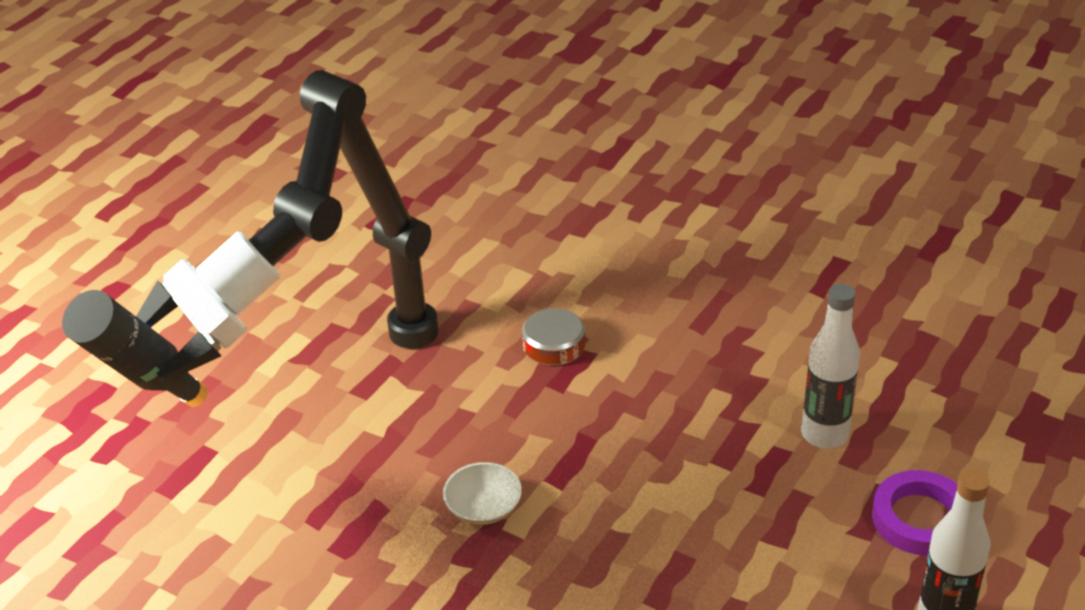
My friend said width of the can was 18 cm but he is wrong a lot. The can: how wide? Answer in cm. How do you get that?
Depth ≈ 203.4 cm
Endpoints: (522, 336), (584, 336)
Span in pixels = 584 − 522 = 62 px
Focal length ≈ 1520 px
Actual span = depth × span in pixels ÷ focal length = 203.4 × 62 ÷ 1520 = 8.3 cm
